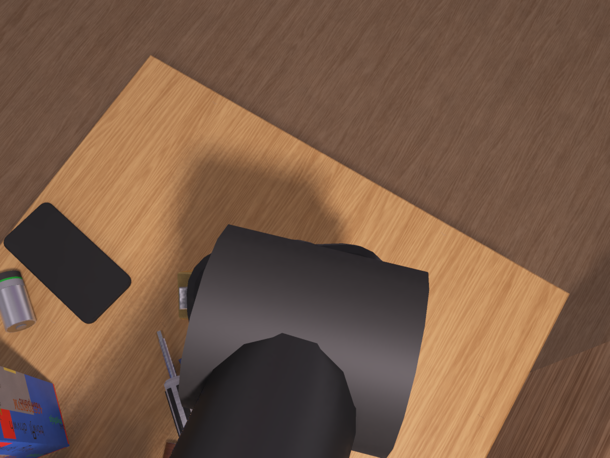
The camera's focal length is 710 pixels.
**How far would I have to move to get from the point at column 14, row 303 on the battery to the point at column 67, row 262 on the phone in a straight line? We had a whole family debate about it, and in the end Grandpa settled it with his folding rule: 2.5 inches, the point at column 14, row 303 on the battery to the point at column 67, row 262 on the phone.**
2.5 inches.

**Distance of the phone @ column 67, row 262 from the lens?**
28 inches.

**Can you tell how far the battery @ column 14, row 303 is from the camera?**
26.6 inches.

